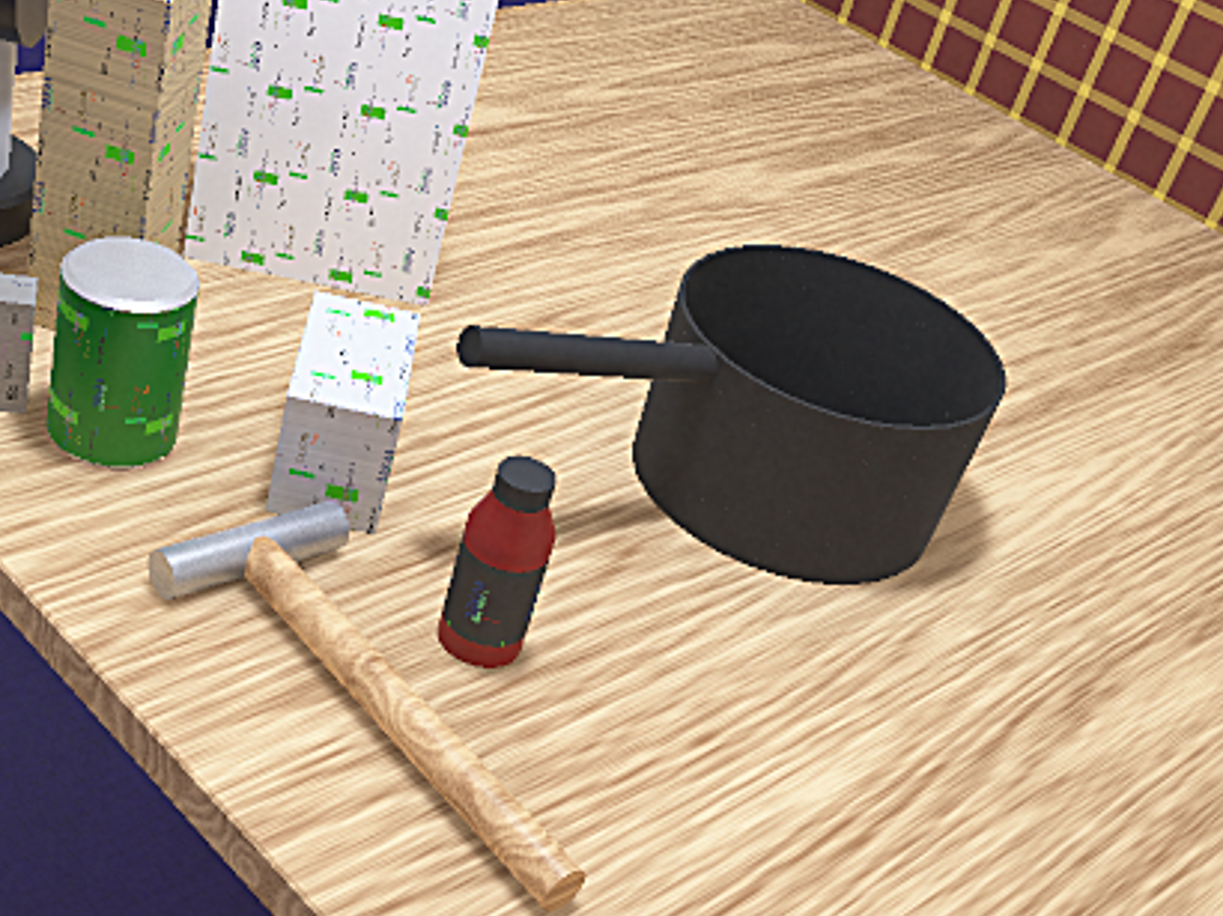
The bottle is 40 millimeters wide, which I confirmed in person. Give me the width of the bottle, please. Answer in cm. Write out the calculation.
Physical span ≈ 4.0 cm (as stated)
No estimate is needed, so the answer is 4.0 cm.
